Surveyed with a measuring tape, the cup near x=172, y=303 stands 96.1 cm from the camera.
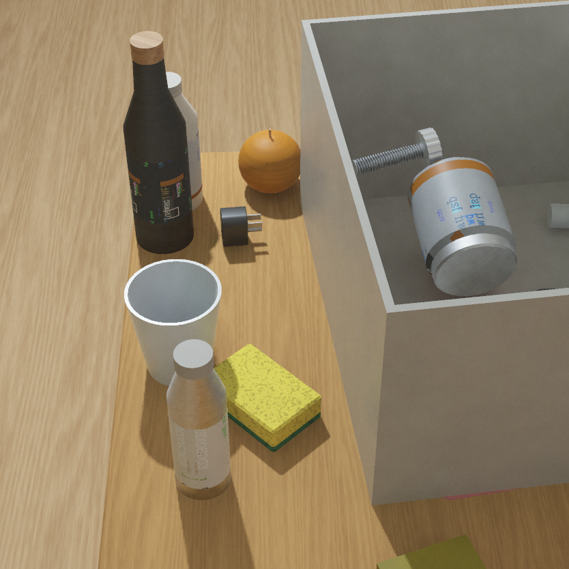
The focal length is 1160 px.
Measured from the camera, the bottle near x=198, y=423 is 80.5 cm away.
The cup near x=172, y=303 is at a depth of 96.1 cm.
